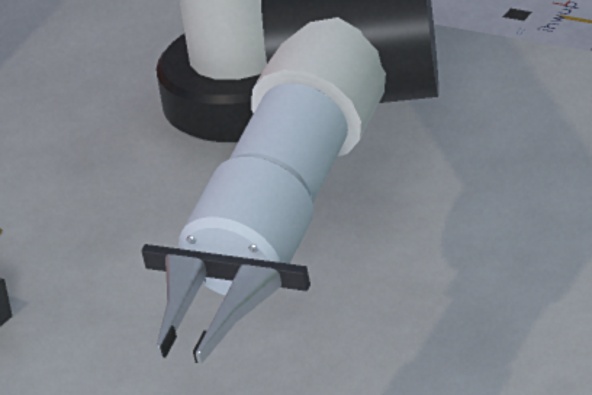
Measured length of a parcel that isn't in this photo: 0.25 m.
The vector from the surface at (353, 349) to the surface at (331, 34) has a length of 0.23 m.
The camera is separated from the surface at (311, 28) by 1.87 m.
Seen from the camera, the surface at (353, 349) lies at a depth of 2.01 m.
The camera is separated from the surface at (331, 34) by 1.86 m.
